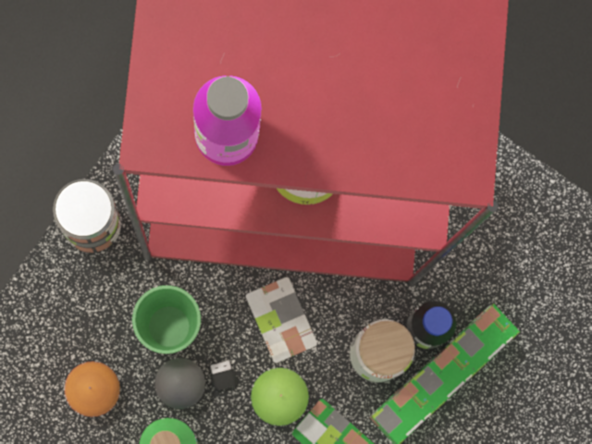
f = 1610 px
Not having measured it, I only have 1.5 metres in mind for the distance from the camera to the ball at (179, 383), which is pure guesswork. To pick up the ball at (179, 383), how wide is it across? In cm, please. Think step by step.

Distance: about 179.1 cm
Endpoints: (162, 400), (197, 365)
Size in pixels = sqrt((197 - 162)^2 + (400 - 365)^2) = 49 px
Physical size = distance * size in pixels / focal length = 179.1 * 49 / 1610 = 5.5 cm
